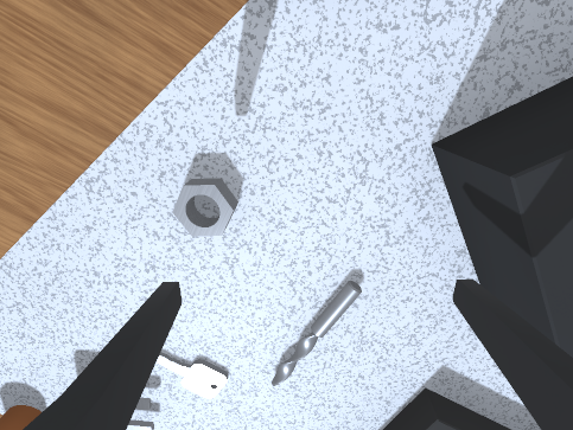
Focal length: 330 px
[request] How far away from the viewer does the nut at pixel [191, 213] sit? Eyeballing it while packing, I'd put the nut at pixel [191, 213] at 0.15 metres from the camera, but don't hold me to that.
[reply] 0.17 metres
